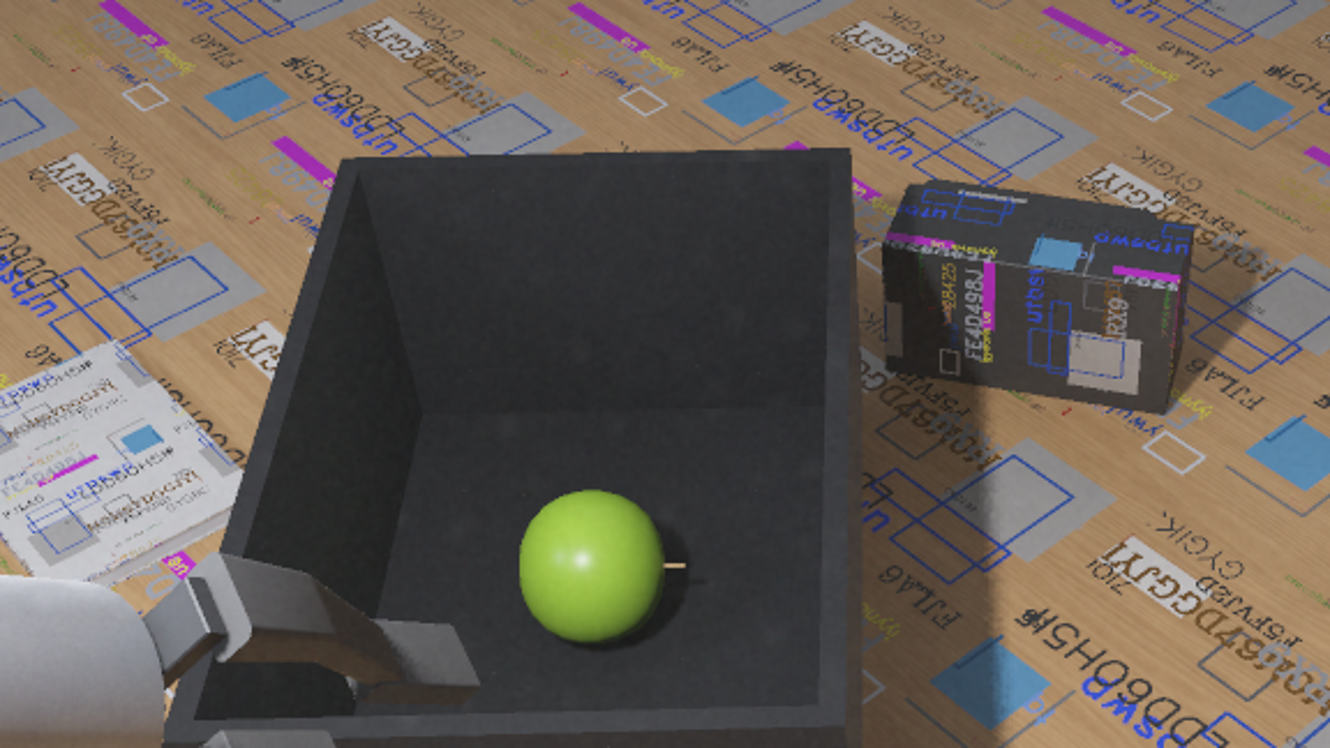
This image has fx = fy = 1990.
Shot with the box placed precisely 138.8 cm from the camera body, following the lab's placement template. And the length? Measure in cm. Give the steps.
Depth ~ 138.8 cm, as given
Edges: (883, 276), (1182, 320)
Size in pixels = sqrt((1182 - 883)**2 + (320 - 276)**2) = 302 px
Actual size = depth * size in pixels / focal length = 138.8 * 302 / 1990 = 21.1 cm
